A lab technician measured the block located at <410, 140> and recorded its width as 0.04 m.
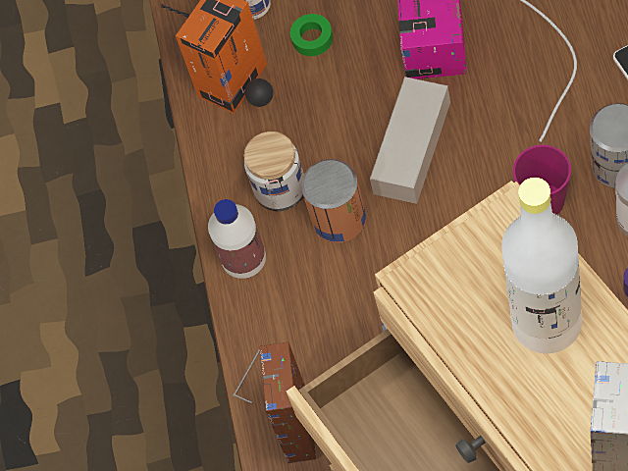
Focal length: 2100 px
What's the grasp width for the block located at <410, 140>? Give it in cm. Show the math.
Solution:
True size = 4.0 cm (your figure)
Answer: 4.0 cm
